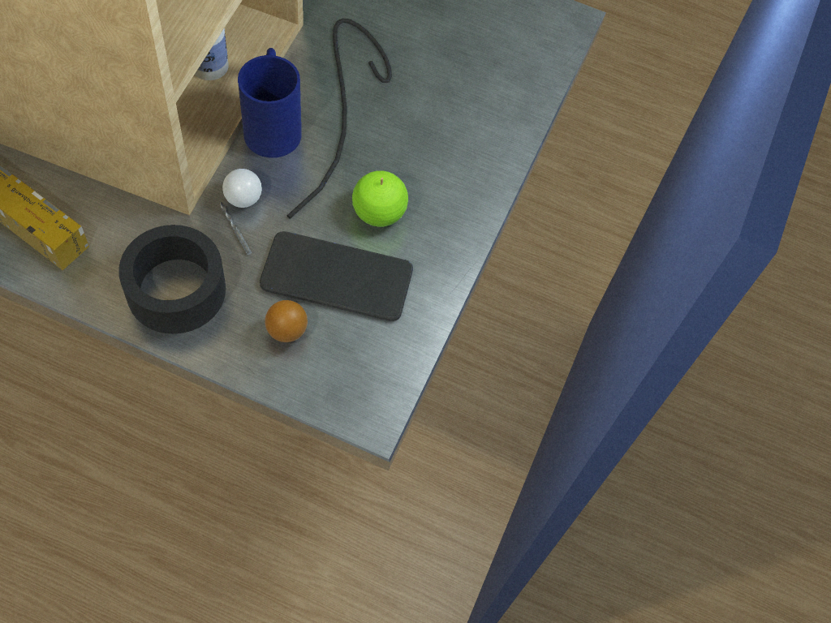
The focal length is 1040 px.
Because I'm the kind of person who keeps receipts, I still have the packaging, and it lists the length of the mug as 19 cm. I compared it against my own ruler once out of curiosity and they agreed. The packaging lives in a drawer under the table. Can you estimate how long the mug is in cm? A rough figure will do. 19 cm.
